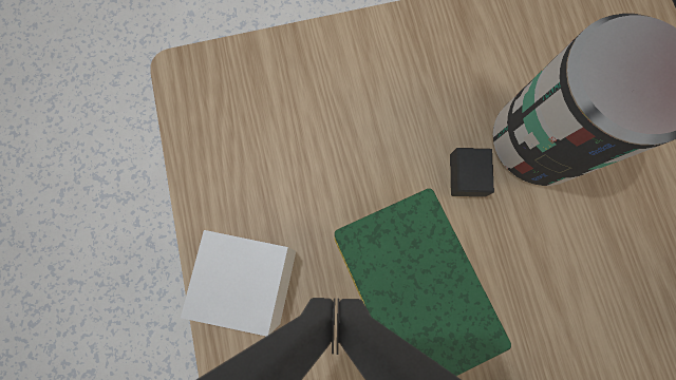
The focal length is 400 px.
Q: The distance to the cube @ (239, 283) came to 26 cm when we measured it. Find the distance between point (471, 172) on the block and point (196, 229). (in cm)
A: Approx. 22.2 centimetres
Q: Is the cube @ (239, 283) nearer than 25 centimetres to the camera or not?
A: No
